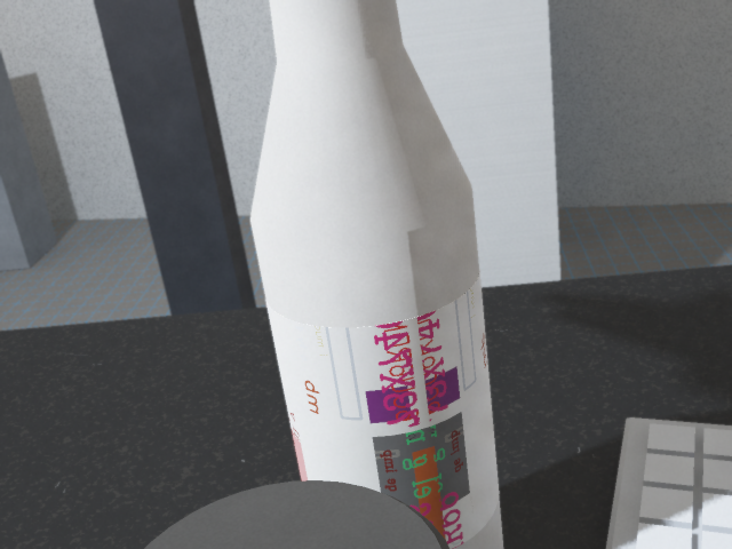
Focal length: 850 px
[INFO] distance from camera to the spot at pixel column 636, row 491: 29.3 cm
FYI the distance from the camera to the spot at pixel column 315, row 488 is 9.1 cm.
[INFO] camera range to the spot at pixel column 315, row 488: 9.1 cm
